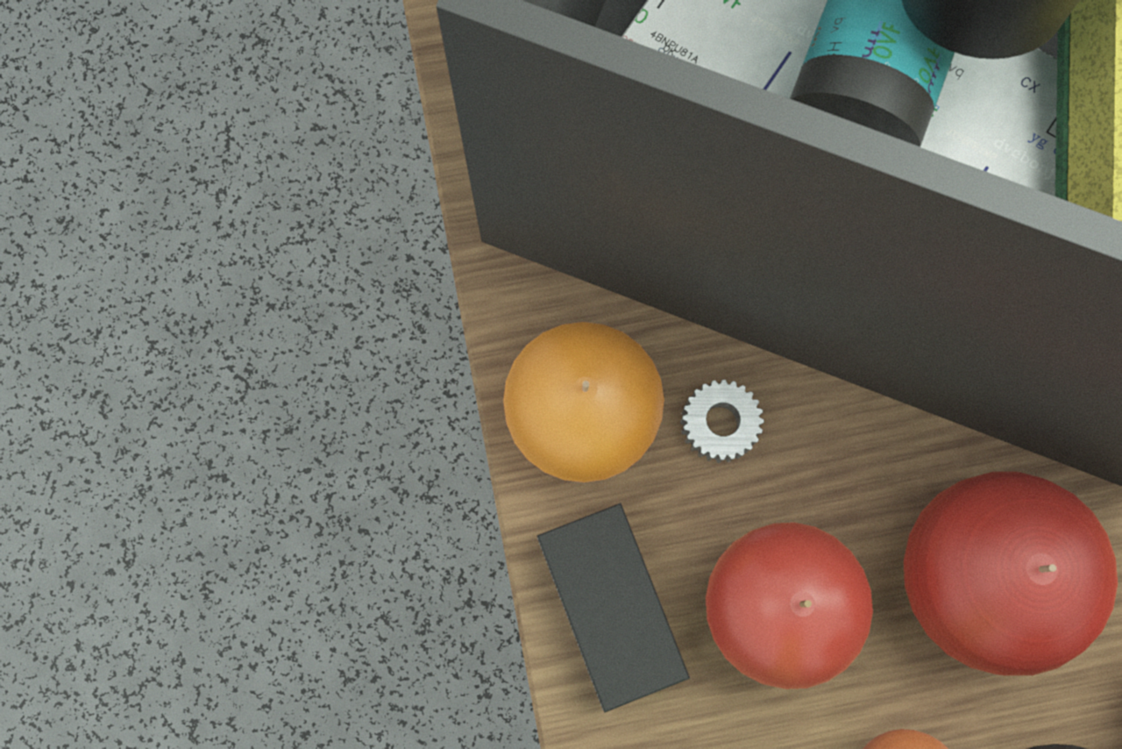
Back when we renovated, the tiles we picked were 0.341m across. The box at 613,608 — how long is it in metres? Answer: Approx. 0.073m
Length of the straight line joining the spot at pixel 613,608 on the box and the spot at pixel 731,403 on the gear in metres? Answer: Approx. 0.098m
